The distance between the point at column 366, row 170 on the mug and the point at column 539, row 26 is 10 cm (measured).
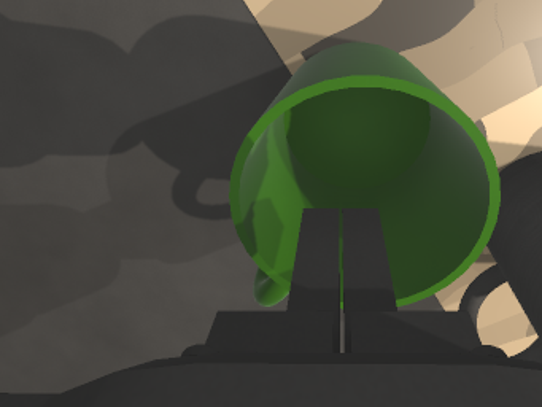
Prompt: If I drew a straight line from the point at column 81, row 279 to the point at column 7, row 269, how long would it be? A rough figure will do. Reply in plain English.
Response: I get 5 cm.

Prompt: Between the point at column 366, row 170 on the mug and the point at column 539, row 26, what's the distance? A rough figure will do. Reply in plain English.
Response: It comes to 10 cm.

